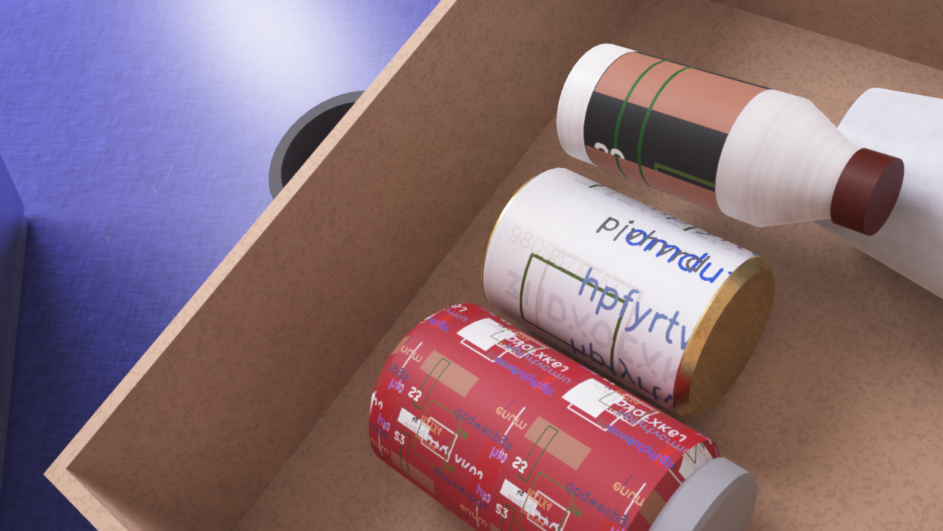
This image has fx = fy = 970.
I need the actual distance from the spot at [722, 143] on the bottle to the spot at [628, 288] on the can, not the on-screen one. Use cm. I'd say 7 centimeters.
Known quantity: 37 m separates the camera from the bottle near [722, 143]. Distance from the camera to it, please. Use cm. About 37 centimeters, going by the photo. Is 37 m a typo?
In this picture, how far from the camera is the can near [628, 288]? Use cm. 39 centimeters from the camera.
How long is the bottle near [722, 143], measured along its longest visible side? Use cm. Approximately 14 centimeters.
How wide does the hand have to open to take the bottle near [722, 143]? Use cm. Something like 5 centimeters.
